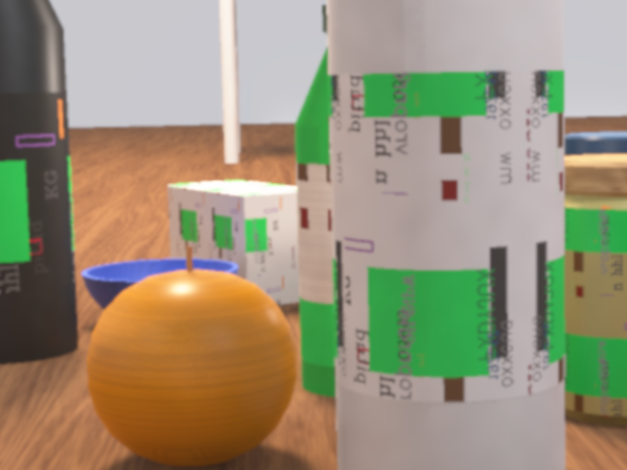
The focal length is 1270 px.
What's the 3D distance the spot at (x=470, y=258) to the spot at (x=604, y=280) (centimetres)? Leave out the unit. 13
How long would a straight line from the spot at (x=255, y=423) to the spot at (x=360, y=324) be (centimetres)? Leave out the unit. 7
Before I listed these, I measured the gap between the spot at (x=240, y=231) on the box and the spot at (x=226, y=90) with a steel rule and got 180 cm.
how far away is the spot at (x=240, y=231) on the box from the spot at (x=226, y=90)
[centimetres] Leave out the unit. 180
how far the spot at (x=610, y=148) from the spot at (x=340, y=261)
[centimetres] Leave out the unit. 50
